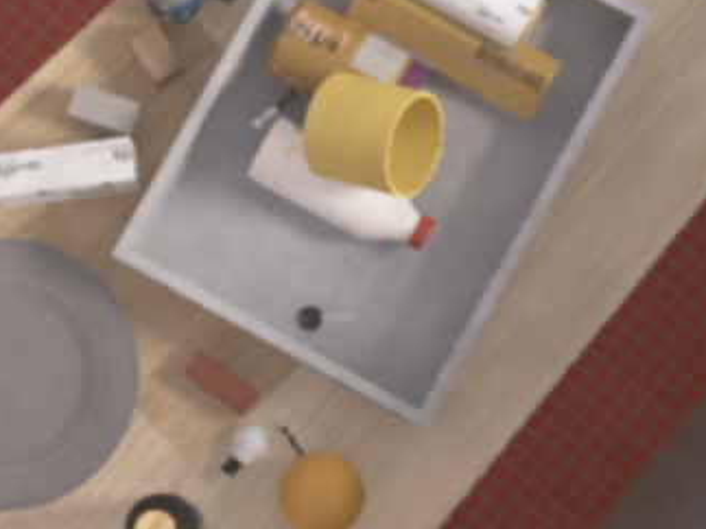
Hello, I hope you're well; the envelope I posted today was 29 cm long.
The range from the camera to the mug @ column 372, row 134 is 243 cm.
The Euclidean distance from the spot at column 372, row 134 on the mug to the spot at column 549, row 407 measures 99 cm.
